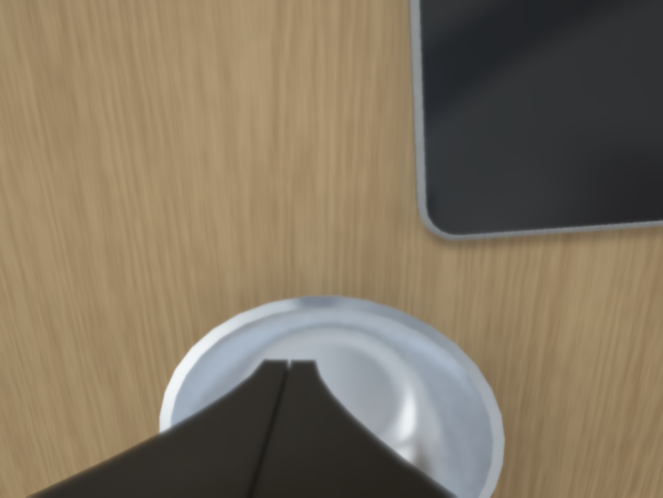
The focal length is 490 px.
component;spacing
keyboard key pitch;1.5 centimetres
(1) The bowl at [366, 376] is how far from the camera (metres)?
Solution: 0.155 m
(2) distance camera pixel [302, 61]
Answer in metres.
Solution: 0.128 m
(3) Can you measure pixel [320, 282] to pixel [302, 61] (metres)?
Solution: 0.063 m
